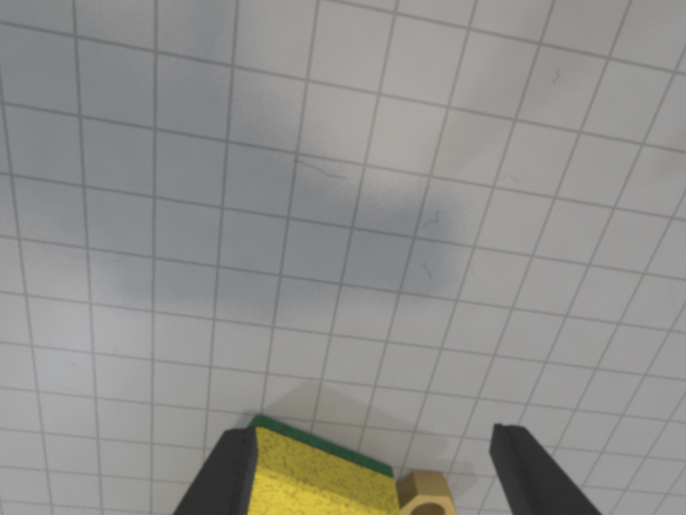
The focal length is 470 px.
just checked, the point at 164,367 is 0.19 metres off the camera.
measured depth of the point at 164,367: 0.19 metres.
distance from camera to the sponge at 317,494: 0.18 metres.
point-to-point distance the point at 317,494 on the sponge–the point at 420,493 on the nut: 0.05 metres.
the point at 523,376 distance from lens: 0.2 metres.
